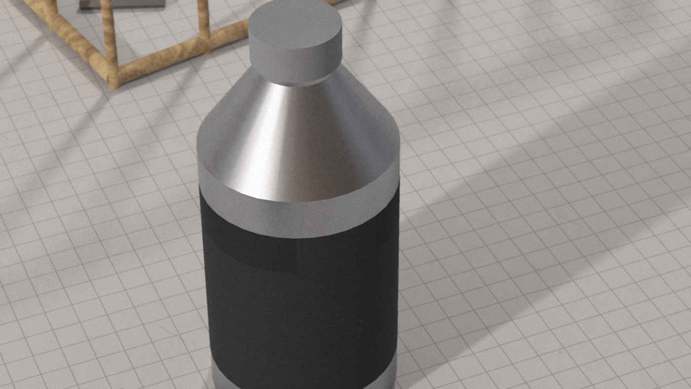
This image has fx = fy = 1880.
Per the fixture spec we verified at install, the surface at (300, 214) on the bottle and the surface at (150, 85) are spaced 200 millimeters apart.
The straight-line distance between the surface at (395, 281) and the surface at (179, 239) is 103 millimeters.
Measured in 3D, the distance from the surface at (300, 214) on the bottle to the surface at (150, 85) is 200 millimeters.
